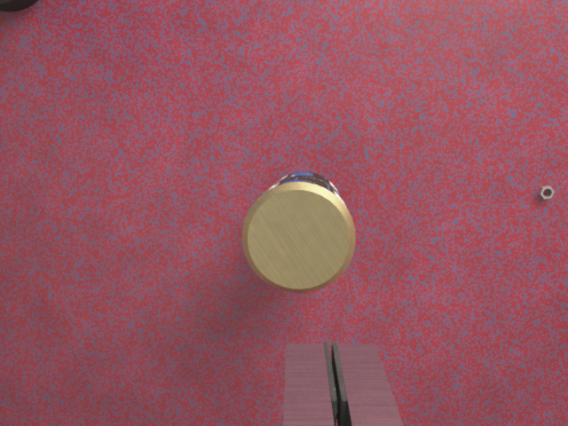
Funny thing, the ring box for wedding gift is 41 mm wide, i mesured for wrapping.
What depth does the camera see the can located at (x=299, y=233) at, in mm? 220 mm
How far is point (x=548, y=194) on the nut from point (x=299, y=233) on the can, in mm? 234 mm
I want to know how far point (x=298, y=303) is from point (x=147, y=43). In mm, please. 262 mm
